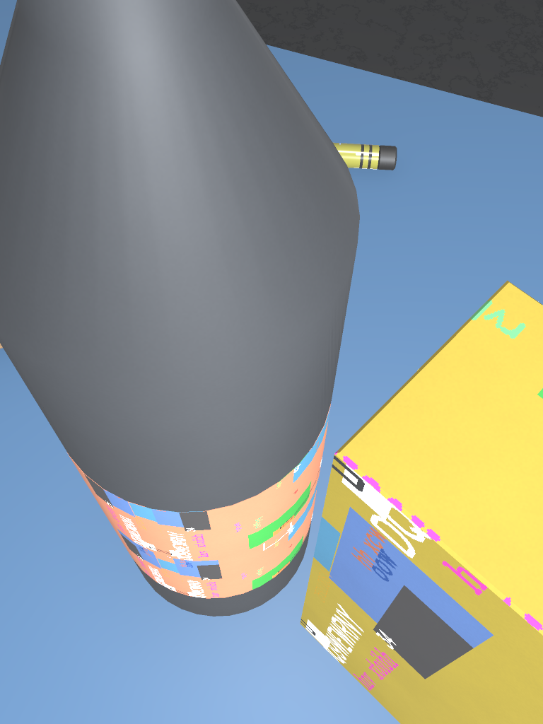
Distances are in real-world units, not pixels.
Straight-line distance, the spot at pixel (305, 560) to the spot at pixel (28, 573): 0.133 m.
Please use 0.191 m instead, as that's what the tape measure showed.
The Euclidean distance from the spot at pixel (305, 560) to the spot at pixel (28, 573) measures 0.191 m.
